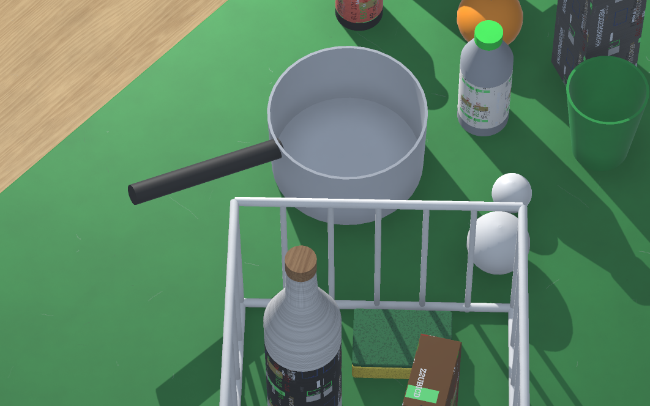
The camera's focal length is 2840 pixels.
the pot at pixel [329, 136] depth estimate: 309 cm
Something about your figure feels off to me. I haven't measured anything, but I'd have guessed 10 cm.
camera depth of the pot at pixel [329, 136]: 309 cm
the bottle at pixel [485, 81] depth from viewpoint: 300 cm
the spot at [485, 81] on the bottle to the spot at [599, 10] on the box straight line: 14 cm
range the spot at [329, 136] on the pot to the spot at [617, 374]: 42 cm
